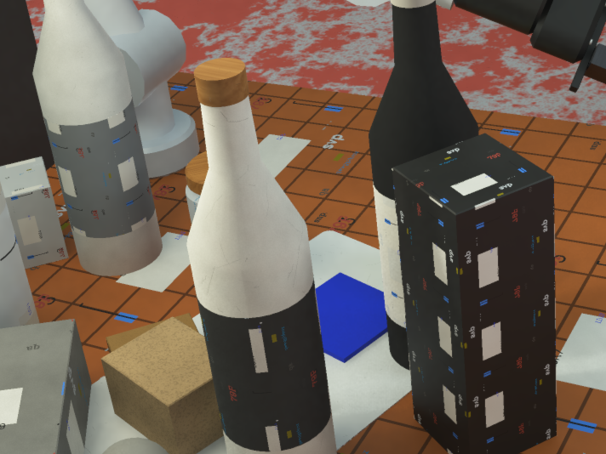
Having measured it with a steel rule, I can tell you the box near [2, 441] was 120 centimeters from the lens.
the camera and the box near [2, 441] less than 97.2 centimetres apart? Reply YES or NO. NO
